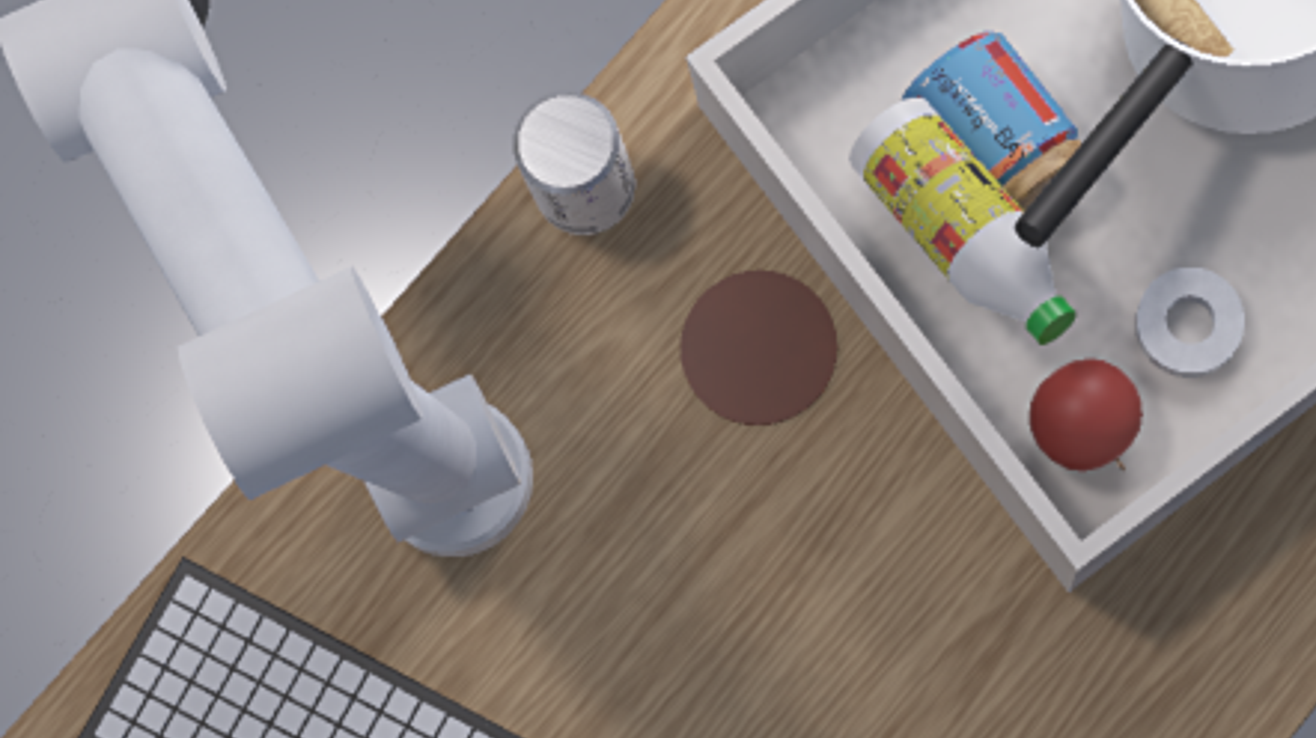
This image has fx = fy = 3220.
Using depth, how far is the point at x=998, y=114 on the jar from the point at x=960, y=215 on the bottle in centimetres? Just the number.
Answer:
9
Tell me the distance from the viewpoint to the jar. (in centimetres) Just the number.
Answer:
204
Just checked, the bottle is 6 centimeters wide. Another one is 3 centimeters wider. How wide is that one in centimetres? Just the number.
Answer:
9
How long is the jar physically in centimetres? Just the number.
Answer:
10
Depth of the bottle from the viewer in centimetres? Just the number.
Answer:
202
